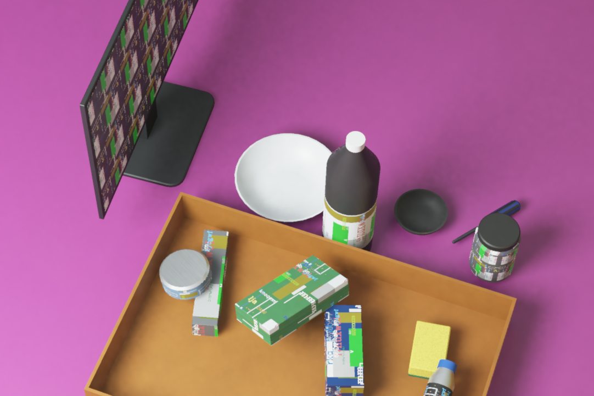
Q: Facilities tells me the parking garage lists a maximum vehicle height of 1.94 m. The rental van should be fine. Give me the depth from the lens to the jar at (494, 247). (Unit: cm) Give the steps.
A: Actual span ≈ 7.4 cm
Opposite edges: (473, 242), (517, 253)
Span in pixels = √((517 - 473)² + (253 - 242)²) = 45 px
Focal length ≈ 1470 px
Distance = focal length · actual span / span in pixels = 1470 · 7.4 / 45 = 241.7 cm
